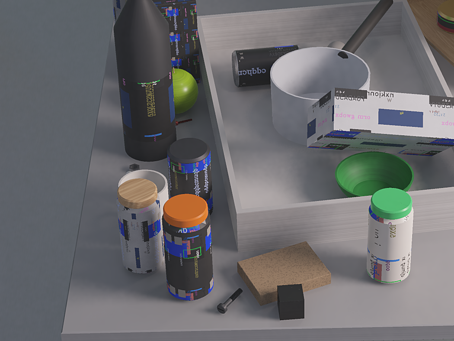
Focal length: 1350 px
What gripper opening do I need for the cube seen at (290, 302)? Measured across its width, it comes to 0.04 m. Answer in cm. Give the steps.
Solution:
Real size = 4.0 cm (from the question)
So the width is 4.0 cm.
